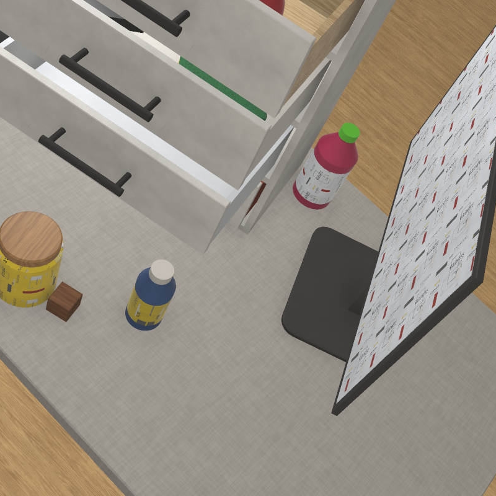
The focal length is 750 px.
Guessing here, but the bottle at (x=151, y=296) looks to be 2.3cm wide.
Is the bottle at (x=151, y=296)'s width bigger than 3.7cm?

yes

